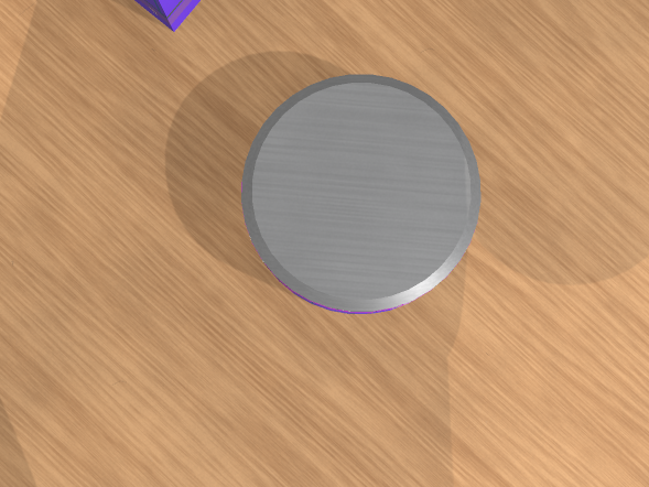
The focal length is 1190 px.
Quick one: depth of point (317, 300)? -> Roughly 417 mm.
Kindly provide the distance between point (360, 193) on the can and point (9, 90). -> approx 145 mm
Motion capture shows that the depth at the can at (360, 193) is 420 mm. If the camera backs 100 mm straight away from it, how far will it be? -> That comes to 520 mm.
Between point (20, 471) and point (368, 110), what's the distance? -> I get 187 mm.
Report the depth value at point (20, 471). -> Depth: 446 mm.
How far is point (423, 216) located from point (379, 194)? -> 17 mm
